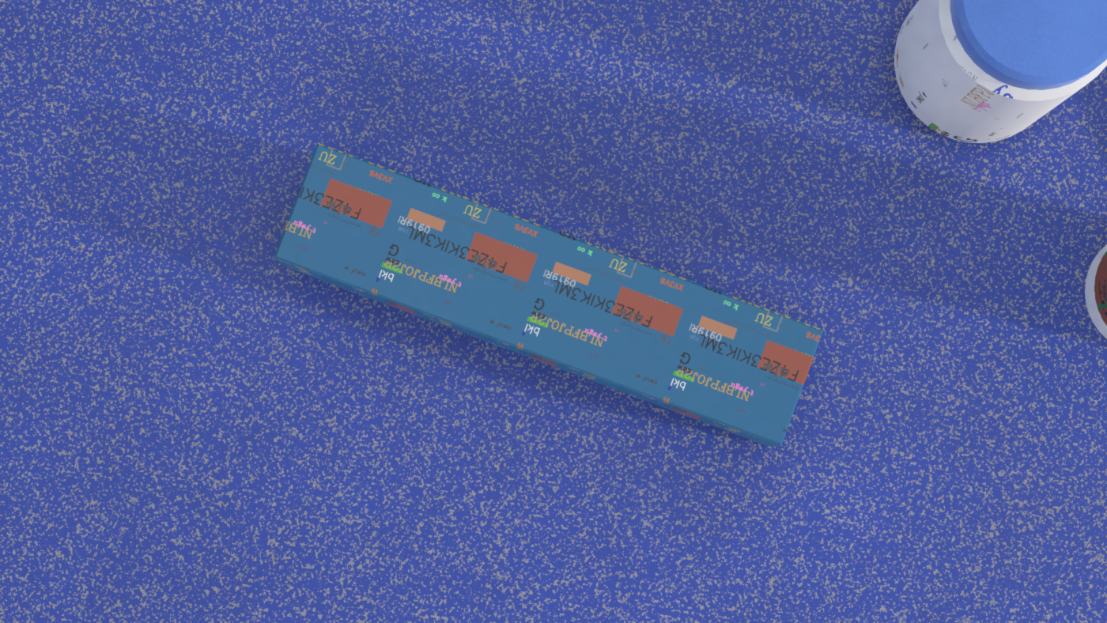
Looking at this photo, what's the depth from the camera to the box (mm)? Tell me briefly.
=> That's 809 mm.
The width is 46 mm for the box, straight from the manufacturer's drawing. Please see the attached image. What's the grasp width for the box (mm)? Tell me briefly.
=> The stated value is 46 mm.
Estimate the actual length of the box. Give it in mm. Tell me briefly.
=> 194 mm end to end.
